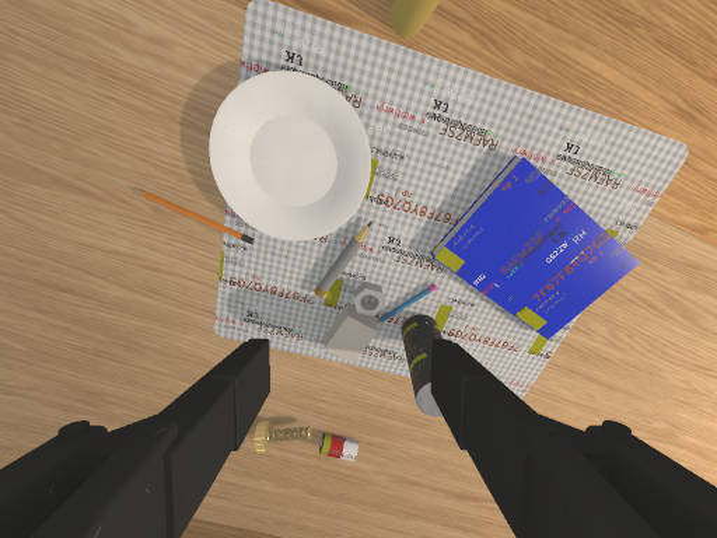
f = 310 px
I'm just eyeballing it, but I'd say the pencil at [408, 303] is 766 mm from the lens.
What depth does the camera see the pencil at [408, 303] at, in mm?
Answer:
428 mm
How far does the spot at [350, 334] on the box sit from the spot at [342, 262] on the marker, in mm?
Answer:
98 mm
